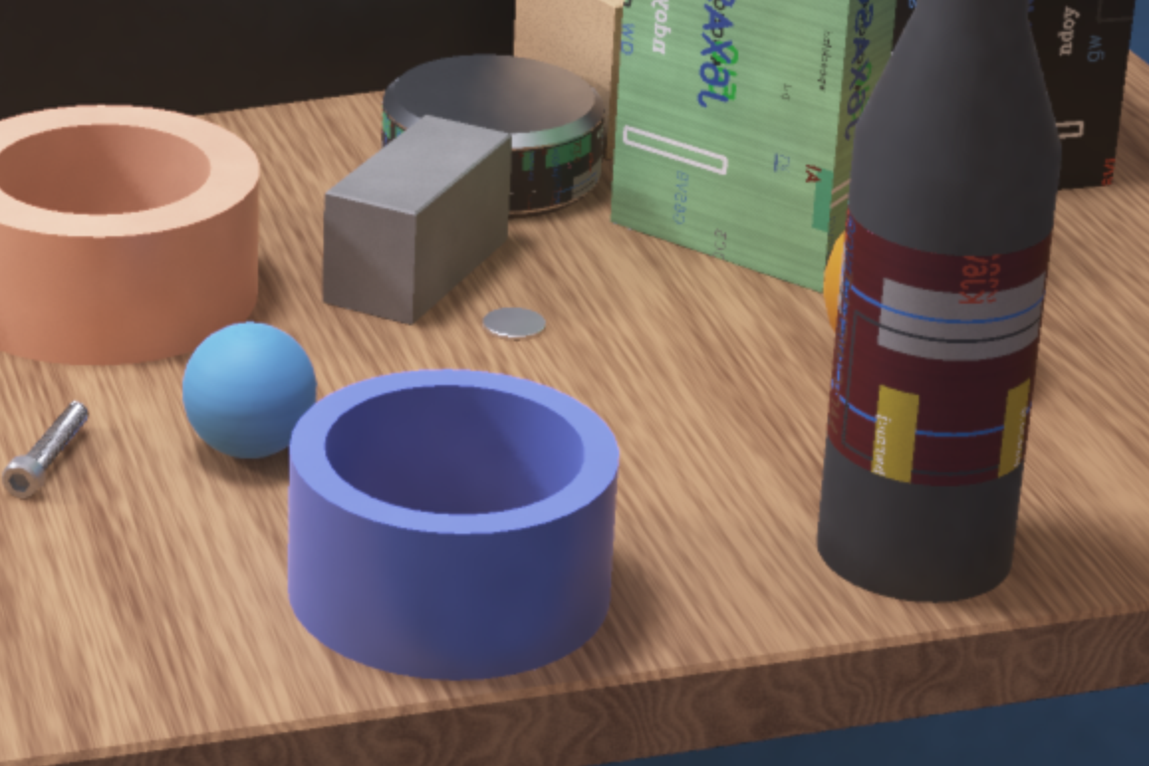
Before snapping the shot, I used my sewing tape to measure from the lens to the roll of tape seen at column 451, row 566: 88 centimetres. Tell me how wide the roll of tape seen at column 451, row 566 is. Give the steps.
Depth ≈ 88.0 cm (as stated)
Edge pixels: (288, 520), (613, 529)
Apparent span = sqrt((613 - 288)^2 + (529 - 520)^2) = 325 px
Focal length ≈ 3080 px
Physical span = depth * apparent span / focal length = 88.0 * 325 / 3080 = 9.3 cm
